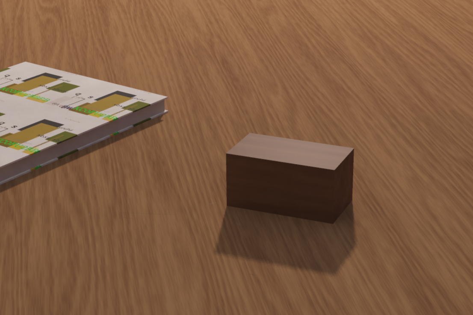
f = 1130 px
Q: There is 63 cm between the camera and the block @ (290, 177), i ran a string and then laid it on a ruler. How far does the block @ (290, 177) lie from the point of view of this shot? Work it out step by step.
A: Depth ≈ 63.0 cm (as stated)
No estimate is needed, so the answer is 63.0 cm.
